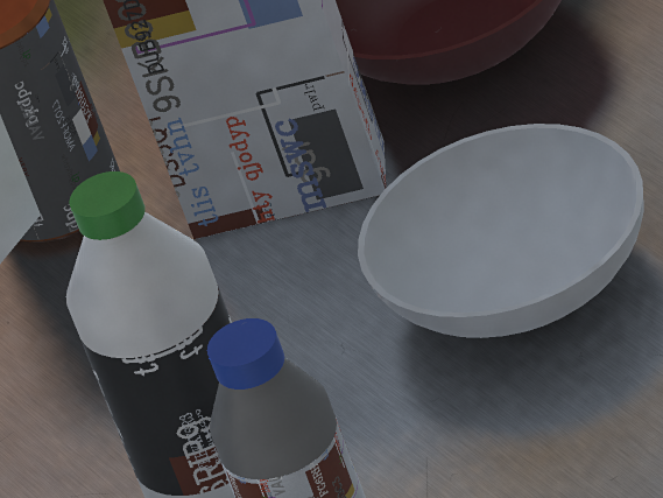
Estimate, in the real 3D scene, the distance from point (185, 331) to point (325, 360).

0.14 m.

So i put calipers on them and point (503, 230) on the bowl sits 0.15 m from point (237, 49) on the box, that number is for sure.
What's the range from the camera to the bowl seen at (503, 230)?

2.37 m.

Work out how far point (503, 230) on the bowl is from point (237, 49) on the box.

0.15 m.

